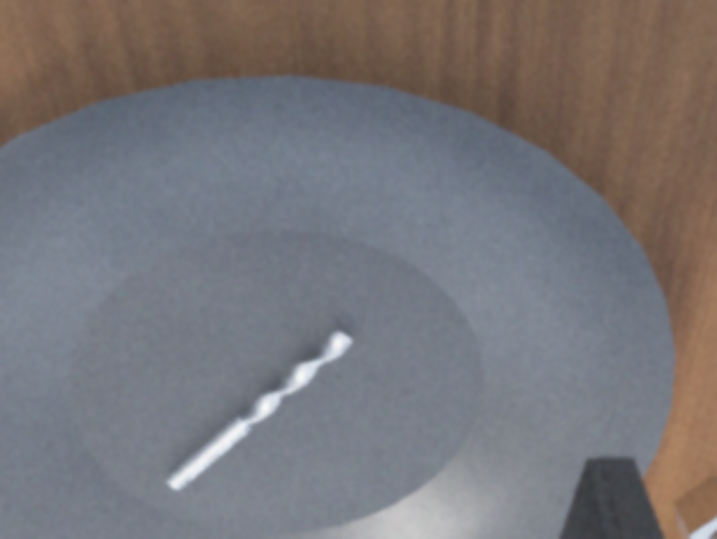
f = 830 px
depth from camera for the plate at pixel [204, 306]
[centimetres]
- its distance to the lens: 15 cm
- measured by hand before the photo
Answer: 15
